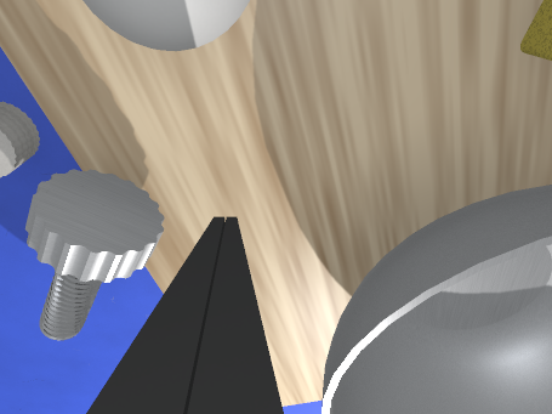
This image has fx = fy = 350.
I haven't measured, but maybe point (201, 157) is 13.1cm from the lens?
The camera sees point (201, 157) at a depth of 14.9cm.
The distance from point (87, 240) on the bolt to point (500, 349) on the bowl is 22.7cm.
